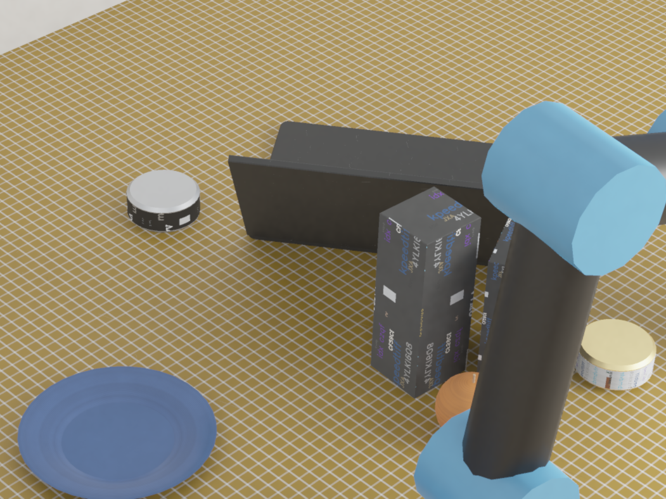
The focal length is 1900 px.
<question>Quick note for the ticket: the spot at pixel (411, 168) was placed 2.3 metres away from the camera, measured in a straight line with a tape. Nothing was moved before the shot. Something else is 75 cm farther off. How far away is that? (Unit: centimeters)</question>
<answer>305 cm</answer>
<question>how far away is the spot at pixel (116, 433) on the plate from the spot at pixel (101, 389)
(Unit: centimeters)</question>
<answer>6 cm</answer>
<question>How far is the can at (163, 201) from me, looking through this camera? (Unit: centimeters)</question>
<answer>219 cm</answer>
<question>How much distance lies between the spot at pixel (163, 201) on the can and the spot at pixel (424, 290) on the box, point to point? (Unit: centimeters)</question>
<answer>42 cm</answer>
